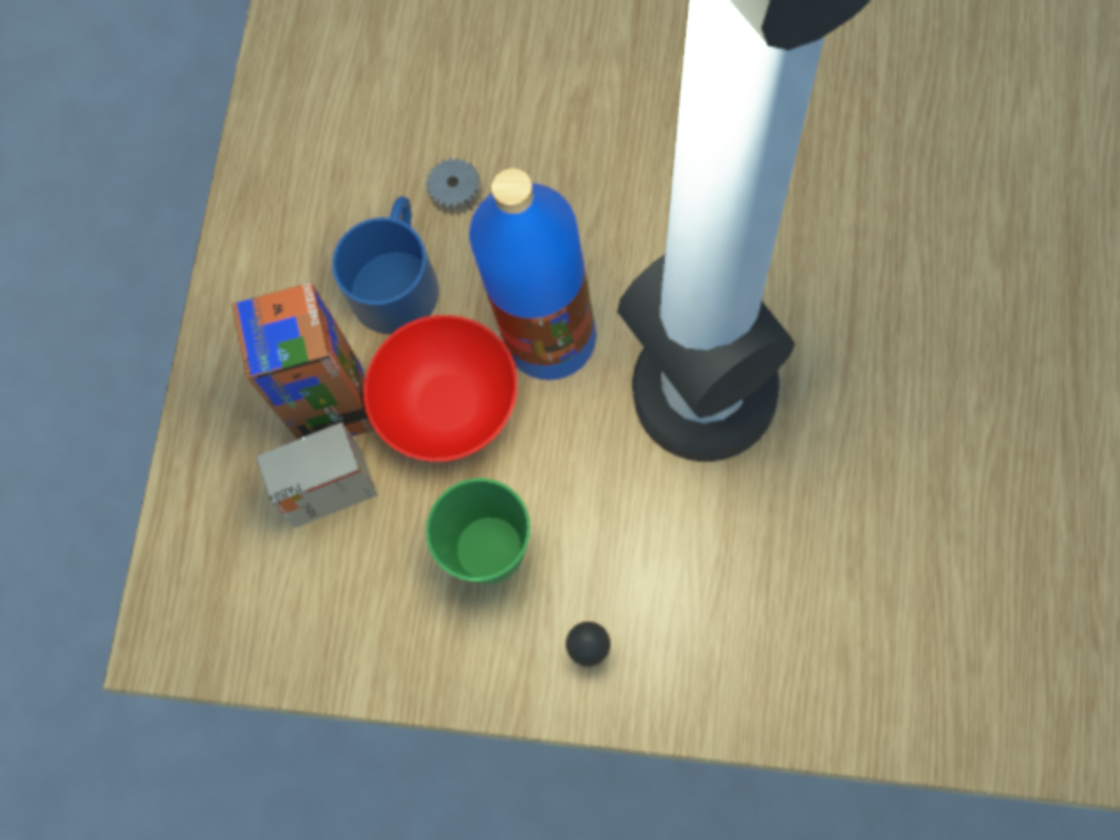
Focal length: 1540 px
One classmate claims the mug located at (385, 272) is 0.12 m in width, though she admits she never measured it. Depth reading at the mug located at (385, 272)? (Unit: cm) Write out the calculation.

Actual size ~ 8.9 cm
Edges: (342, 290), (426, 250)
Size in pixels = sqrt((426 - 342)**2 + (290 - 250)**2) = 93 px
Depth = focal length * actual size / size in pixels = 1540 * 8.9 / 93 = 147.4 cm
